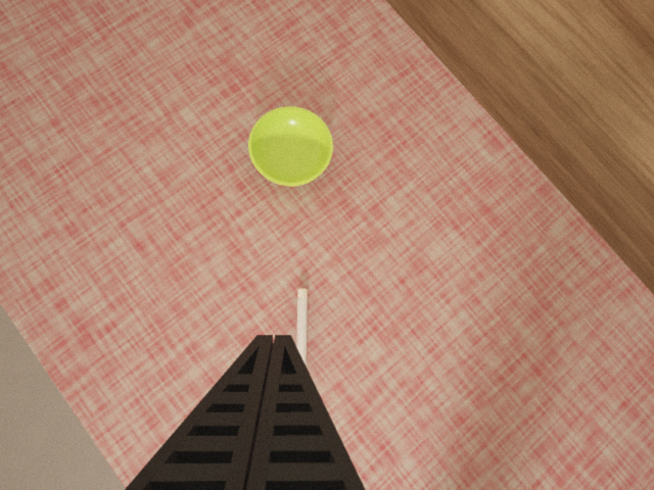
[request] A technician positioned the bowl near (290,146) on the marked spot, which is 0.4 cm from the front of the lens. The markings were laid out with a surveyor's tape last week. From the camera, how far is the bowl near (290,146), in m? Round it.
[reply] It looks closer to 0.4 m, so I'd double-check that 0.4 cm.
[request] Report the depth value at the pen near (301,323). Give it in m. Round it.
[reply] ~0.36 m
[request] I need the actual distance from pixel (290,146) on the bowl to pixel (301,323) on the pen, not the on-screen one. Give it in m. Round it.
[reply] ~0.19 m
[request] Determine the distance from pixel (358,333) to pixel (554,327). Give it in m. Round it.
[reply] ~0.21 m
